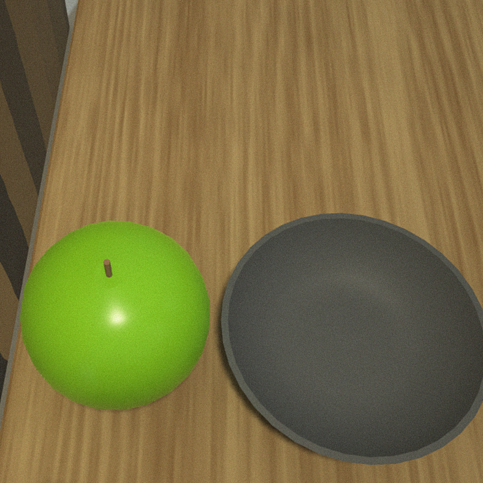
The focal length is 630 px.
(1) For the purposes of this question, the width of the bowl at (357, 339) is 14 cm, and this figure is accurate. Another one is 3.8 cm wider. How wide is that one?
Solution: That would be 17.8 cm.
